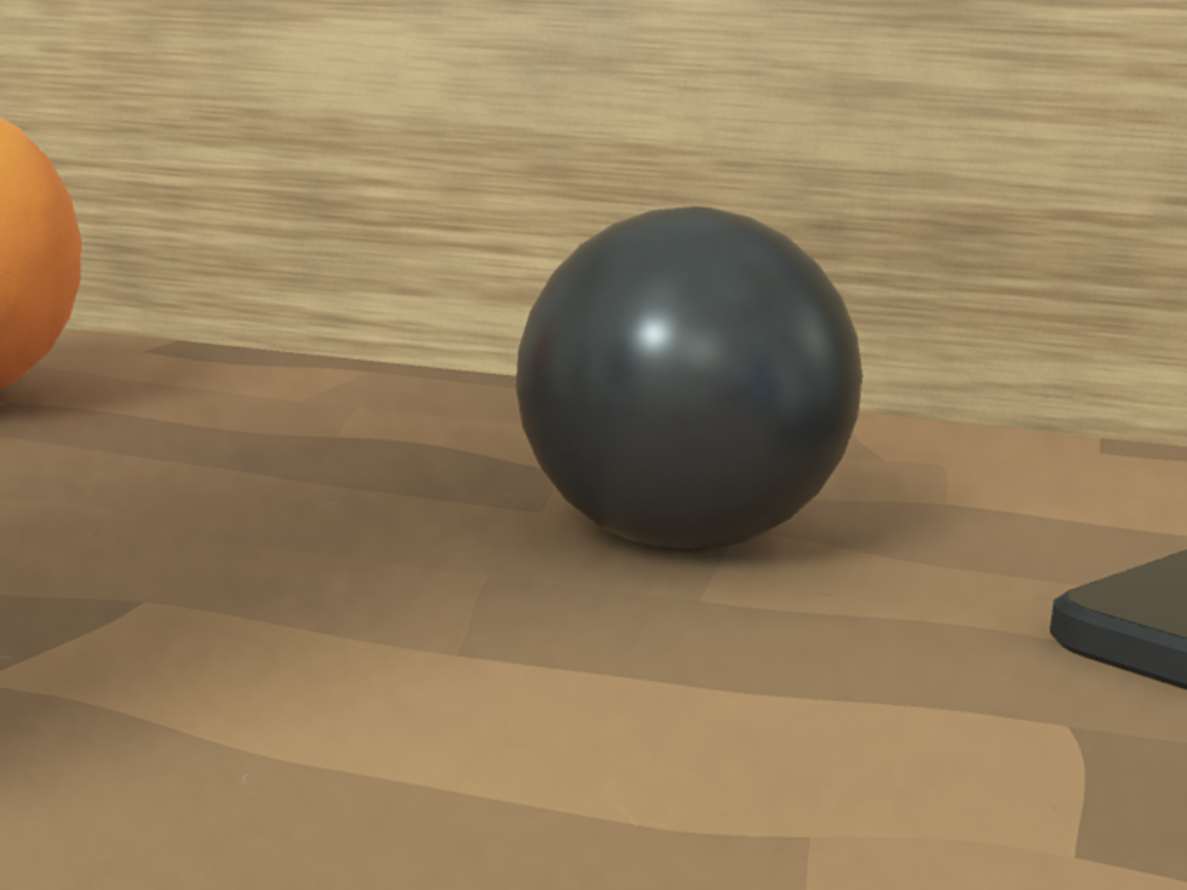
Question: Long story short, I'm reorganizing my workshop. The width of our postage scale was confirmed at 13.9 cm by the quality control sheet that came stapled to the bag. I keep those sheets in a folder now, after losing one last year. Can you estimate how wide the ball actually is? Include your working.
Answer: Depth: about 29.0 cm
Opposite edges: (535, 302), (843, 456)
Apparent size = sqrt((843 - 535)^2 + (456 - 302)^2) = 344 px
Focal length: about 1550 px
True size = depth * apparent size / focal length = 29.0 * 344 / 1550 = 6.4 cm
